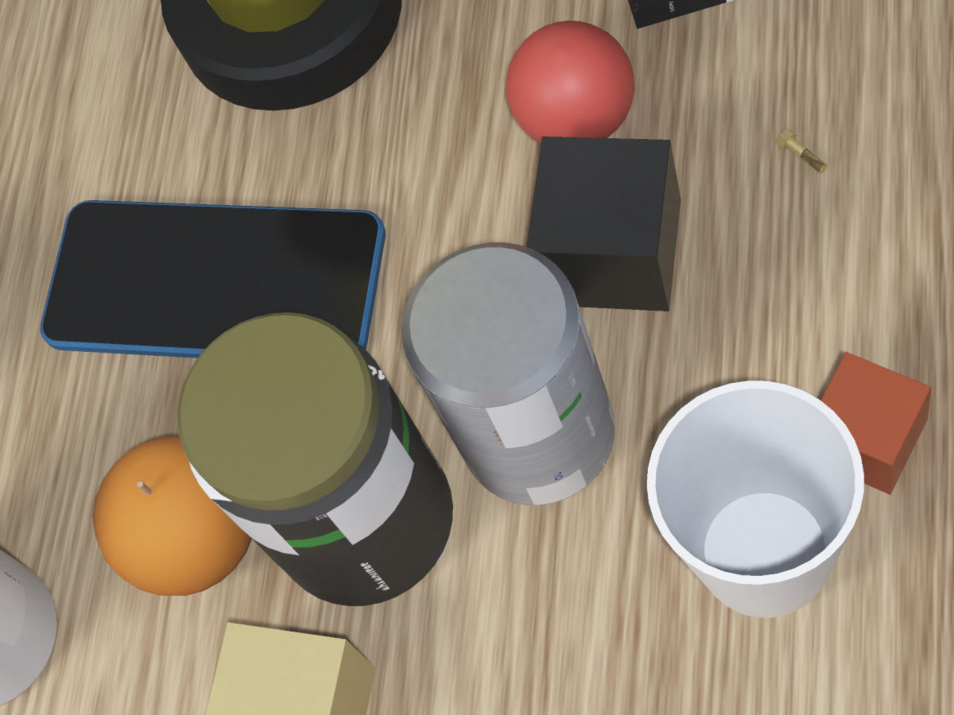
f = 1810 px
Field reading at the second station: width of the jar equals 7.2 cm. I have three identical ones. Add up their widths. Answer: 21.6 cm
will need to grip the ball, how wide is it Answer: 5.3 cm
